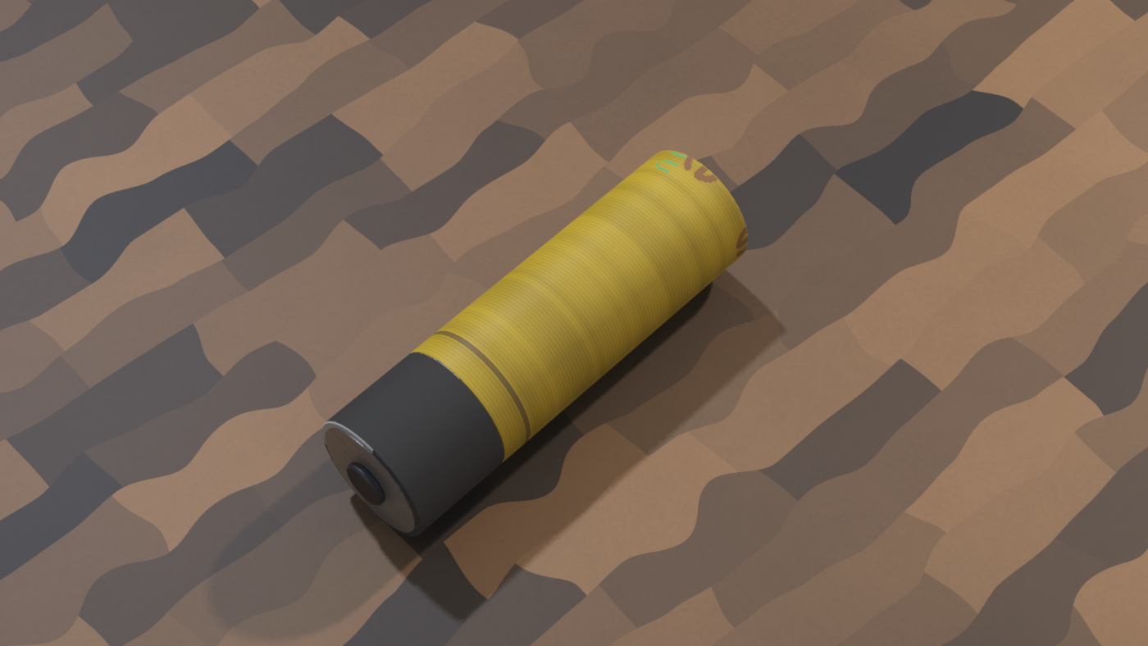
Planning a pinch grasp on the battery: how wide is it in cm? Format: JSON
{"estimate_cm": 2}
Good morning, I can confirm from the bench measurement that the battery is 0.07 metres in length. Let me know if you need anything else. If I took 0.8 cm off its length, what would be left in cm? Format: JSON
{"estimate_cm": 6.2}
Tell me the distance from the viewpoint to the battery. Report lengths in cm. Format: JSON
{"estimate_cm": 27.3}
